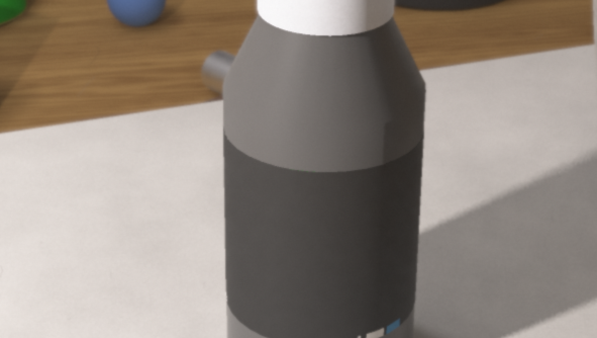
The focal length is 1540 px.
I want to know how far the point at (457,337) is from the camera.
Approximately 38.5 centimeters
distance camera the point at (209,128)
Approximately 48.7 centimeters
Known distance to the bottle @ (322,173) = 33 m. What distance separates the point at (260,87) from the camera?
Approximately 33.3 centimeters
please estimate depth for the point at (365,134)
Approximately 33.1 centimeters
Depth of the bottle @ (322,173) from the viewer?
That 33 m doesn't fit this picture. I'd estimate 33.3 centimeters.
